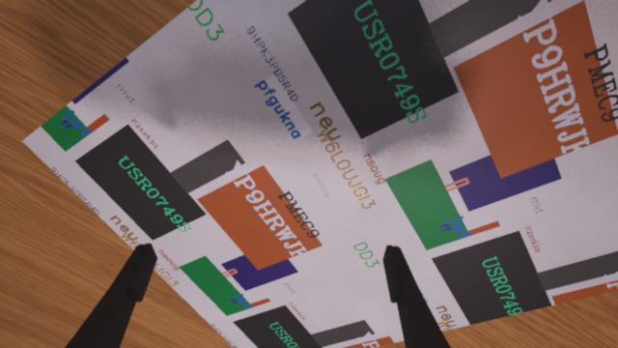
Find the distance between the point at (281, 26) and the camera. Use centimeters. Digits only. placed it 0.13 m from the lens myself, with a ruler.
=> 13
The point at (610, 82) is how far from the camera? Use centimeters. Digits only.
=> 12.4
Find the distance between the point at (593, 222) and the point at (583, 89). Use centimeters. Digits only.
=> 6.2
